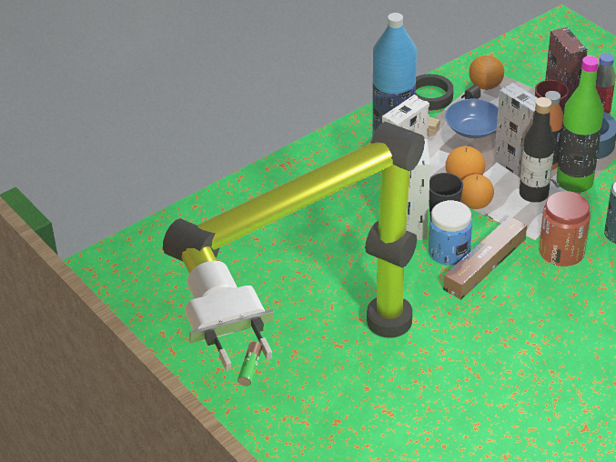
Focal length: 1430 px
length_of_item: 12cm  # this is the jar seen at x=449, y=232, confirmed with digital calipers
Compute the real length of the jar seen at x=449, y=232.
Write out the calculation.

Physical size: about 12.0 cm, as given
Answer: 12.0 cm
